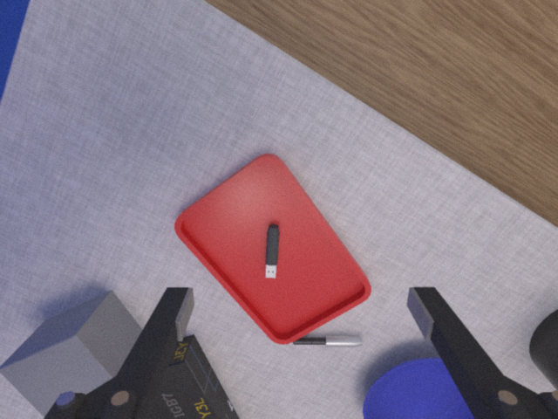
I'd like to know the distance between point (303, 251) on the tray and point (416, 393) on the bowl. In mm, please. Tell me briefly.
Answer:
The distance is about 190 millimeters.
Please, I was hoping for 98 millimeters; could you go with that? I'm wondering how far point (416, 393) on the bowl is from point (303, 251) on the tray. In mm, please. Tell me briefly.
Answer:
It comes to 190 millimeters.
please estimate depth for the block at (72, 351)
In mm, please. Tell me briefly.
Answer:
It's about 262 millimeters away.
